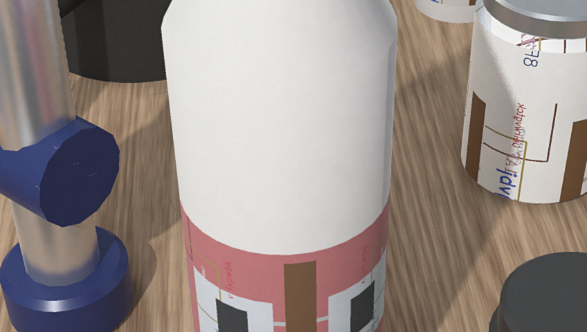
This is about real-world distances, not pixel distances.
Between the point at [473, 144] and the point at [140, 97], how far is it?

Straight line: 24.5 centimeters.

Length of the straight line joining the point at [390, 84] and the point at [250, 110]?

My estimate is 5.9 centimeters.

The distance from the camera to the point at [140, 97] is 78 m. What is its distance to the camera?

Roughly 77.6 centimeters. The 78 m figure must have the wrong number or unit.

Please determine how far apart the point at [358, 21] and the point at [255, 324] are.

About 14 centimeters apart.

